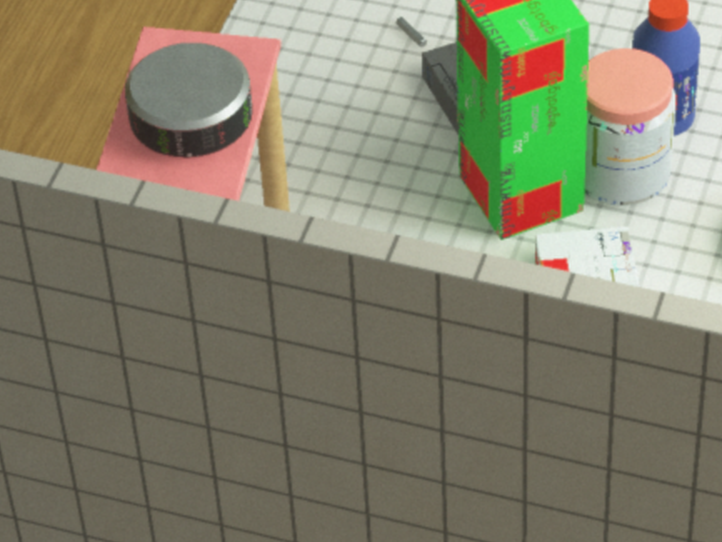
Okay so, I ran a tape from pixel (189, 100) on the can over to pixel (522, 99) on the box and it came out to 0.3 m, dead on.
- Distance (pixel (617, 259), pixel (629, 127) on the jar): 0.12 m
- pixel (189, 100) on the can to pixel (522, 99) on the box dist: 0.3 m
